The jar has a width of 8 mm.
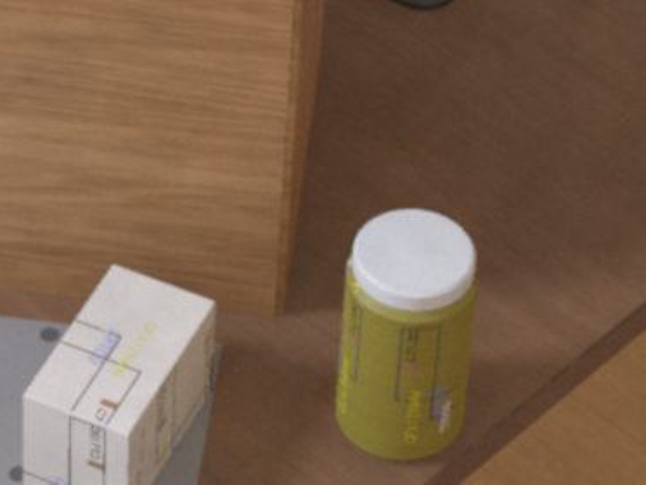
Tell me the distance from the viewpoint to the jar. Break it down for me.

8 mm can't be right, so I'll go by the picture.
True span ~ 7.5 cm
Edges: (341, 329), (469, 339)
Span in pixels = sqrt((469 - 341)**2 + (339 - 329)**2) = 128 px
Focal length ~ 3940 px
Distance from the camera = focal length * true span / span in pixels = 3940 * 7.5 / 128 = 230.9 cm
